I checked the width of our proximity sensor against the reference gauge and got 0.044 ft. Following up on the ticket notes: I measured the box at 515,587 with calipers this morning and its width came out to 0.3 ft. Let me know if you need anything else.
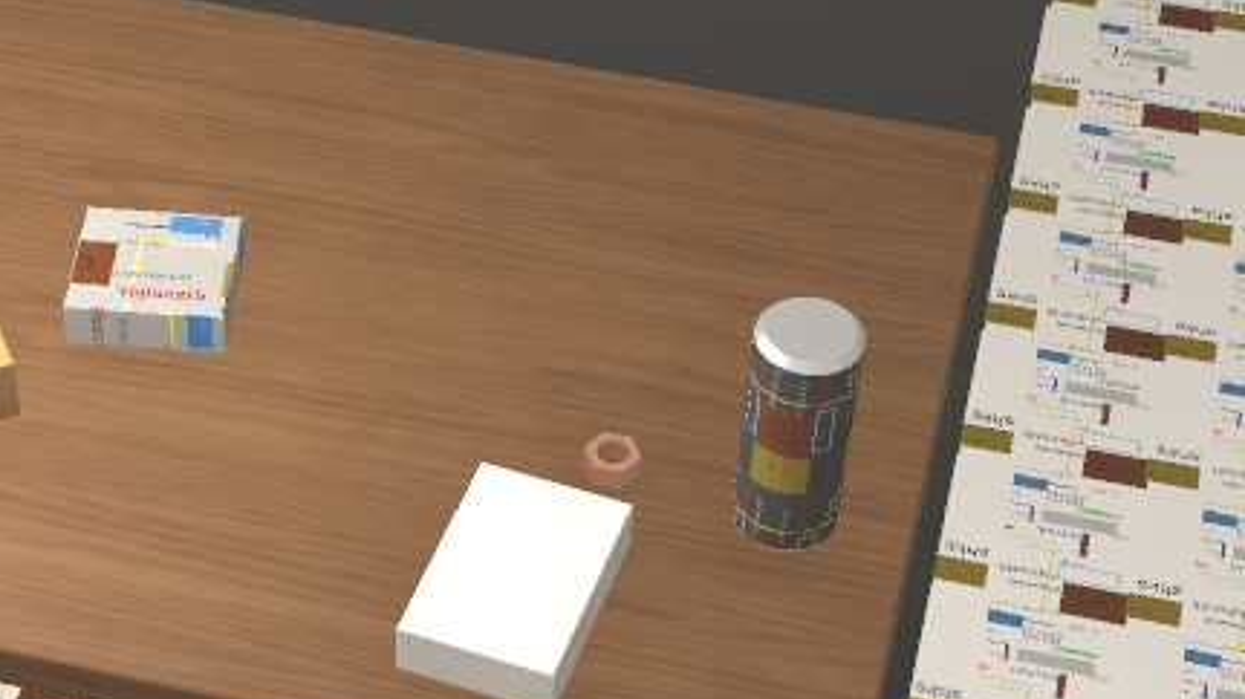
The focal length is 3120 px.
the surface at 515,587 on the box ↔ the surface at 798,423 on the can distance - 0.6 ft
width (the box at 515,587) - 0.3 ft
